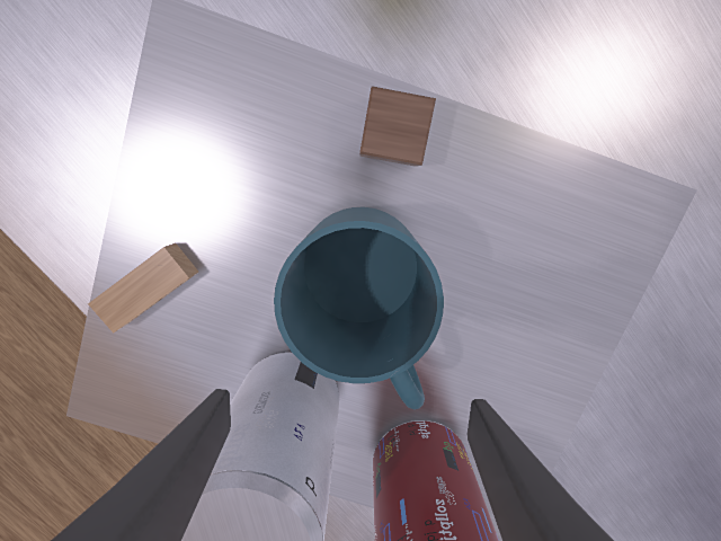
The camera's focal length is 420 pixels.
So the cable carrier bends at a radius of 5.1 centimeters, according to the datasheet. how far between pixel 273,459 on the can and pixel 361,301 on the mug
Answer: 11.6 centimeters
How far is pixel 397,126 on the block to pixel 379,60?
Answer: 5.3 centimeters
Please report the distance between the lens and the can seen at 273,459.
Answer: 17.6 centimeters
